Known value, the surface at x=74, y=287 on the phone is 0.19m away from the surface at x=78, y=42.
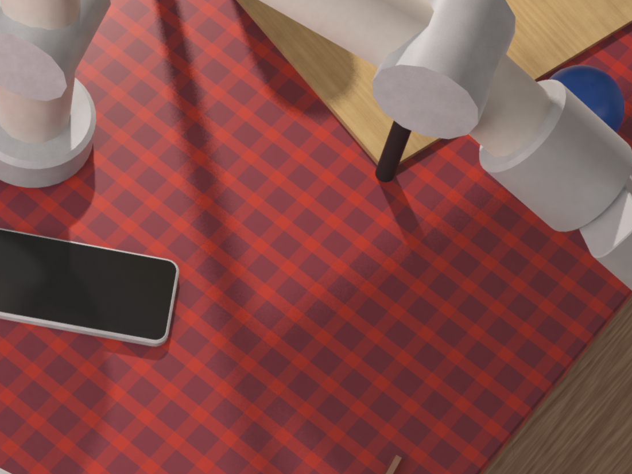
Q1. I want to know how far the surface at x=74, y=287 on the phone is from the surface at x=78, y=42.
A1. 0.19m

